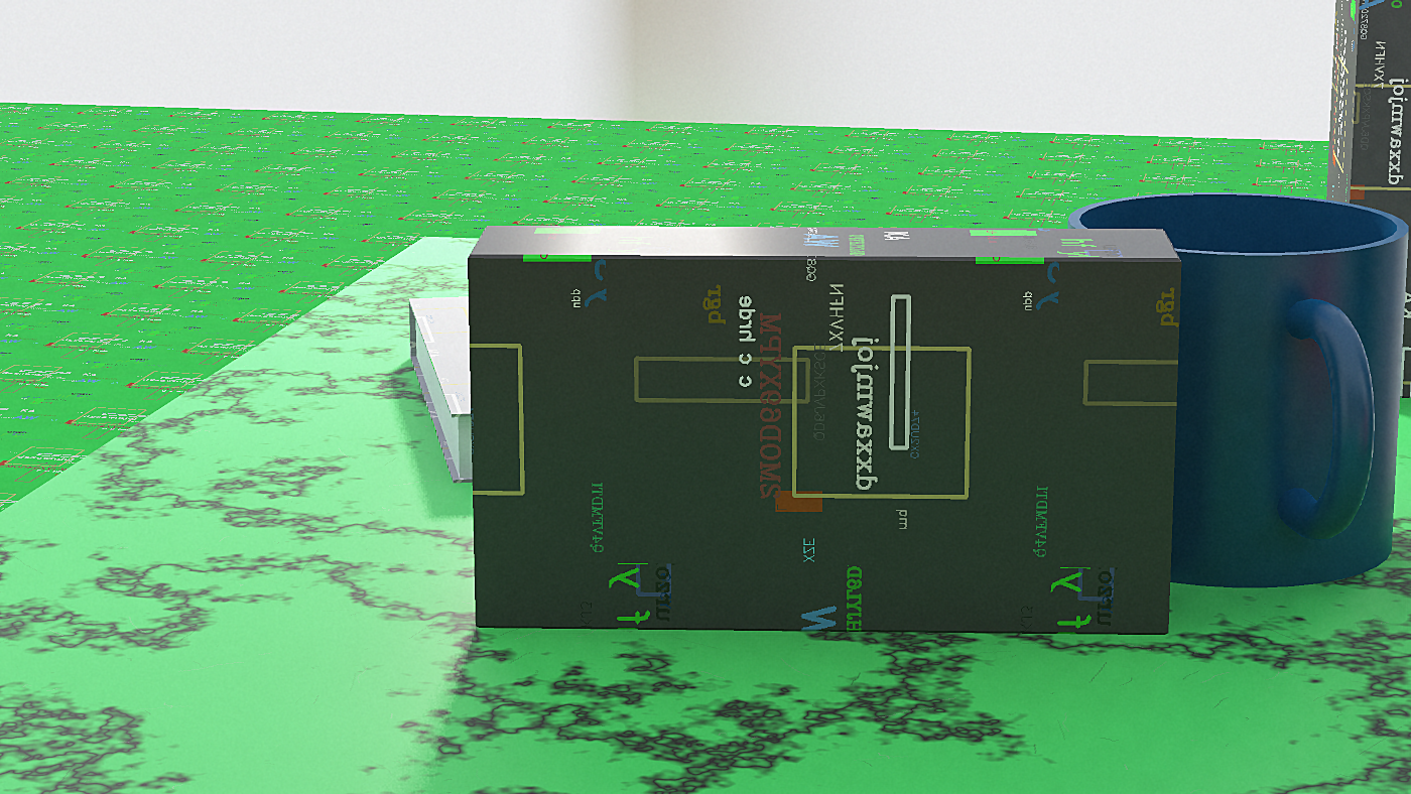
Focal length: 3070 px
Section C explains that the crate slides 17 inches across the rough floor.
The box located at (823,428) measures 4 inches across.
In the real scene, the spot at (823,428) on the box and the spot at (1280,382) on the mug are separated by 4.9 inches, point to point.
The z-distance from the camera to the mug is 31 inches.
